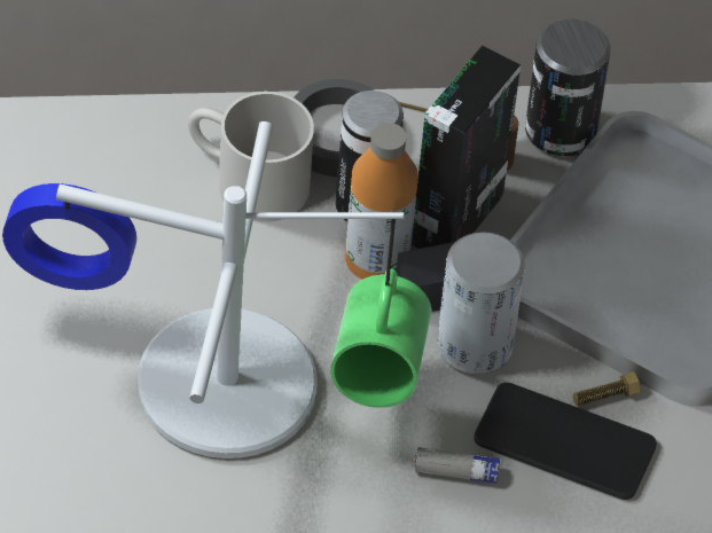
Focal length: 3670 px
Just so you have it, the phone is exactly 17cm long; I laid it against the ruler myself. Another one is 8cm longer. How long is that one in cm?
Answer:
25cm.
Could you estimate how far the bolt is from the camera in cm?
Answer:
Roughly 370cm.
